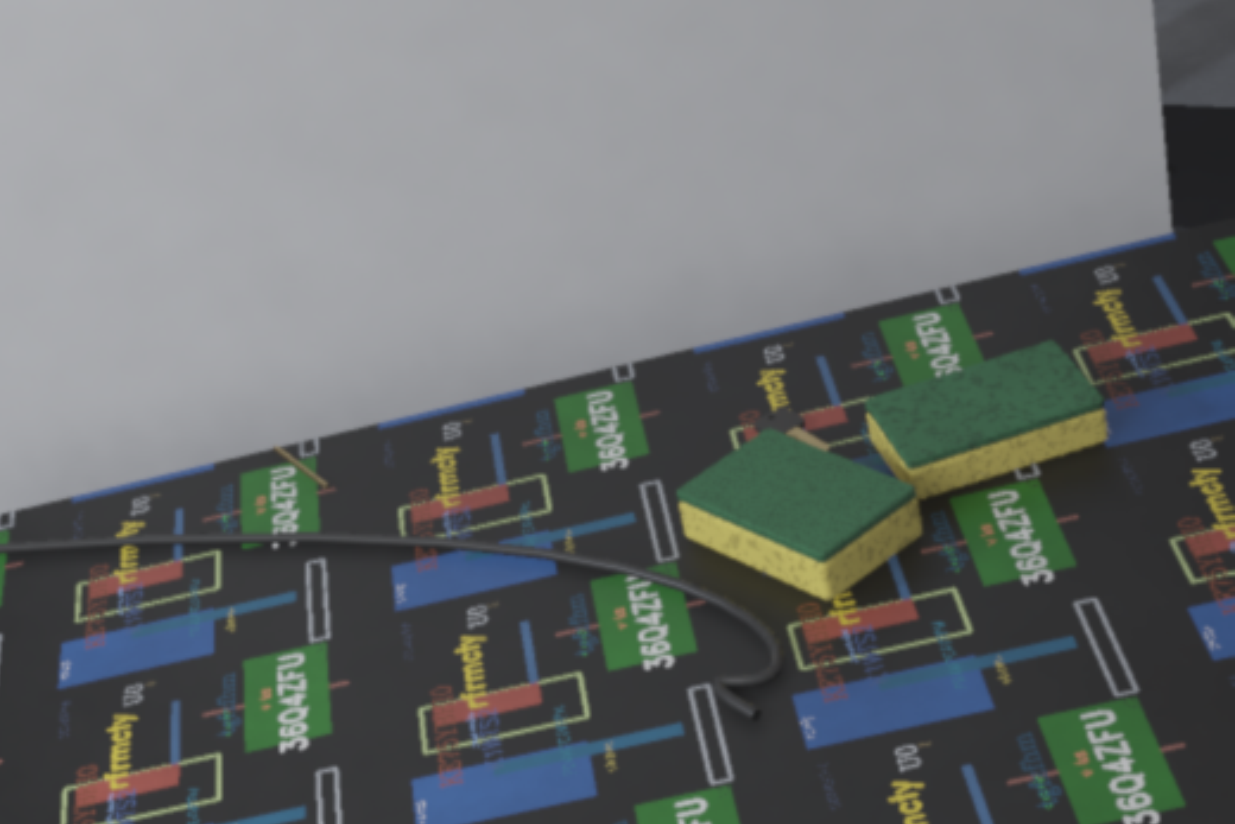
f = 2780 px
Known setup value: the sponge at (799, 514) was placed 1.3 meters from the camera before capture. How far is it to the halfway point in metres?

It works out to 0.65 meters.

